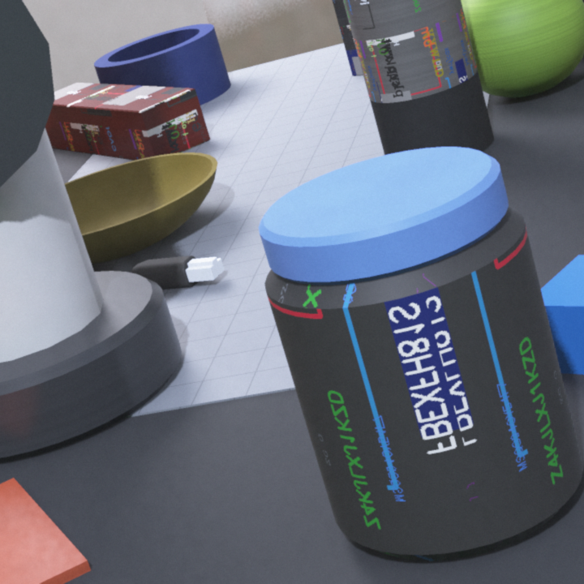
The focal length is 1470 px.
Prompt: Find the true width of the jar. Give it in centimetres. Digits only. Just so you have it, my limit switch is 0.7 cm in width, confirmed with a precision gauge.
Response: 7.6

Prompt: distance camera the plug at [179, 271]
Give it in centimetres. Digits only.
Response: 73.9

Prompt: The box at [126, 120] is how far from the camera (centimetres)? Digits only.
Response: 101.6

